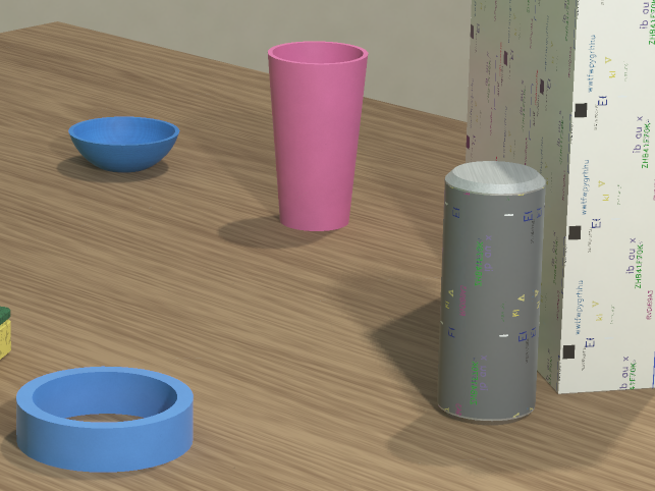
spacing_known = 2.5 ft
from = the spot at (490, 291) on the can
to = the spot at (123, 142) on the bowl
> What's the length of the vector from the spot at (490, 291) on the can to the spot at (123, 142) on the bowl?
2.5 ft
